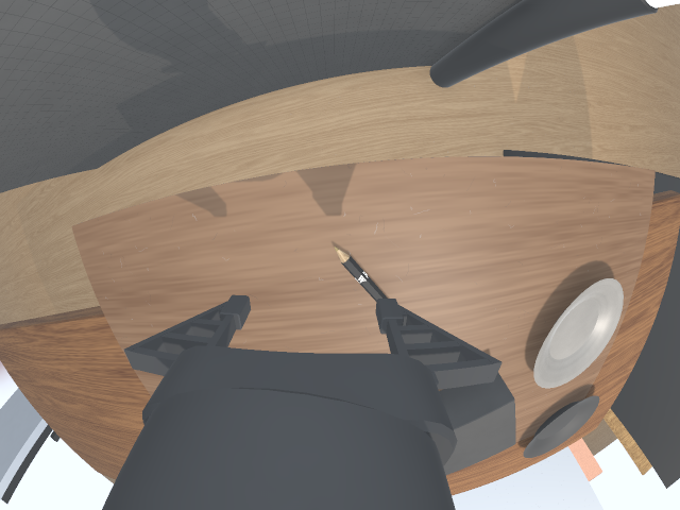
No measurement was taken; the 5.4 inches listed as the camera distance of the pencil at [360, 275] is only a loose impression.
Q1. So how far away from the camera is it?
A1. 7 inches

